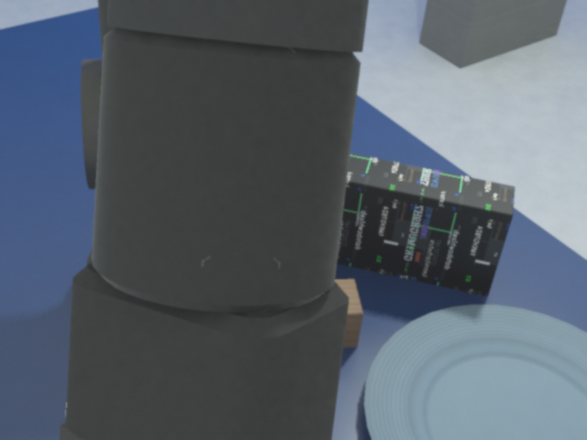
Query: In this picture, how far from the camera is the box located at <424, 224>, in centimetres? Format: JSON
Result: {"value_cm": 71.9}
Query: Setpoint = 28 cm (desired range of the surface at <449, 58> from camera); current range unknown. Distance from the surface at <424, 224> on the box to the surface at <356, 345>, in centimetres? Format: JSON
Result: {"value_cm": 11.7}
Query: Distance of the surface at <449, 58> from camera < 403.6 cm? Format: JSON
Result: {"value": true}
